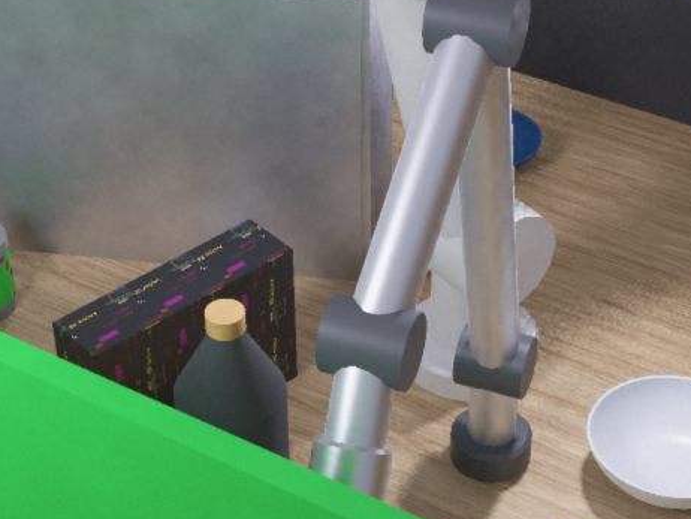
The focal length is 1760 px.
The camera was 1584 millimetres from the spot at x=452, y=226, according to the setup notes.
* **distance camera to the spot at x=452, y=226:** 1584 millimetres.
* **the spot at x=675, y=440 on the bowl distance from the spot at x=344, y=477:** 551 millimetres.
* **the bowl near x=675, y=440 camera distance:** 1638 millimetres.
